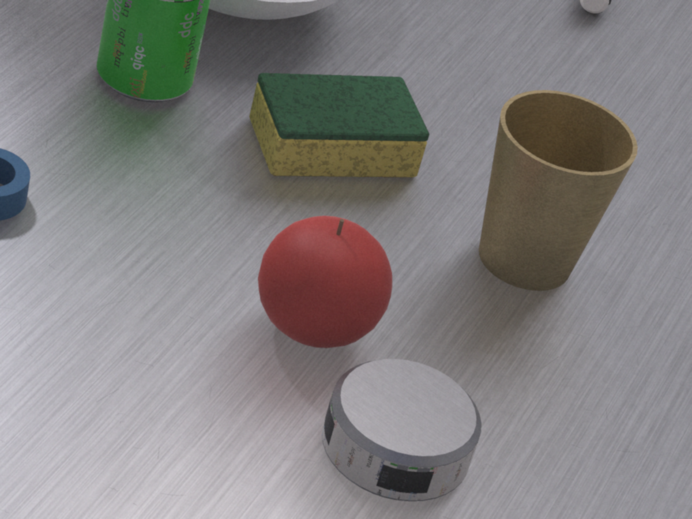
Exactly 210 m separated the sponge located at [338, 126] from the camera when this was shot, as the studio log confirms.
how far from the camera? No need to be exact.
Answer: About 1.32 m, going by the photo. Is 210 m a typo?
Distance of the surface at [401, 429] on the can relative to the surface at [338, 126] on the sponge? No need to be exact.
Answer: 0.28 m.
